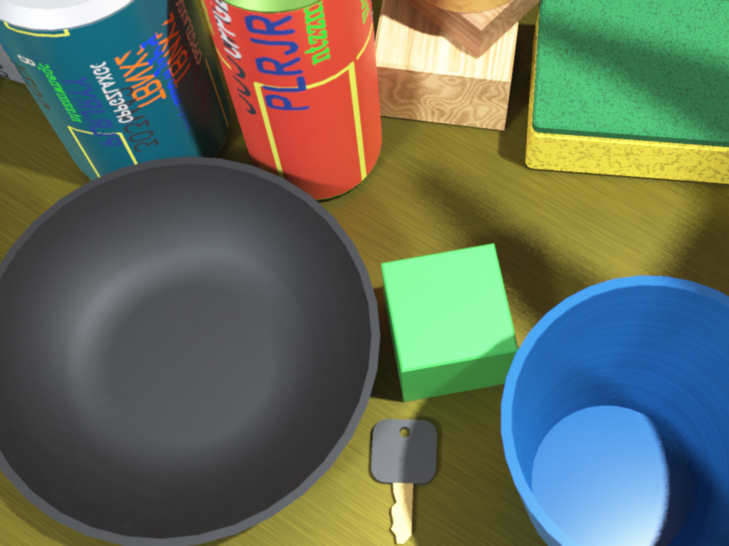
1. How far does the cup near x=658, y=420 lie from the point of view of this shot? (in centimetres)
About 39.5 centimetres.
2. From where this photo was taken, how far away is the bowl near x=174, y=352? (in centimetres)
About 41.7 centimetres.
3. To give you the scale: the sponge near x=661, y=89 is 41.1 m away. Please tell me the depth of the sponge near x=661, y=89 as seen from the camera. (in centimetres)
It looks closer to 41.1 centimetres, so I'd double-check that 41.1 m.
